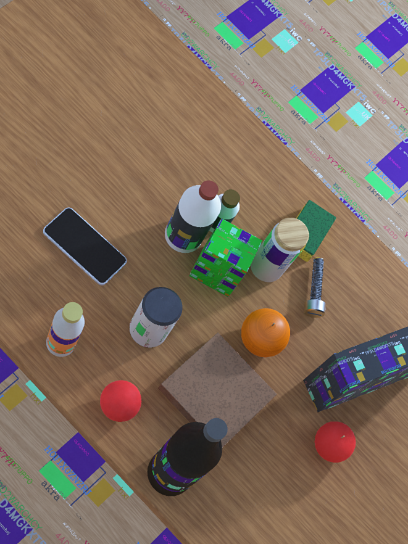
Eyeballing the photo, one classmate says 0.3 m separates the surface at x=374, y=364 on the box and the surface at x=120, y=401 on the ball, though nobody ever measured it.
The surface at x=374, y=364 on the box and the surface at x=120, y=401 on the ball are 0.4 m apart.
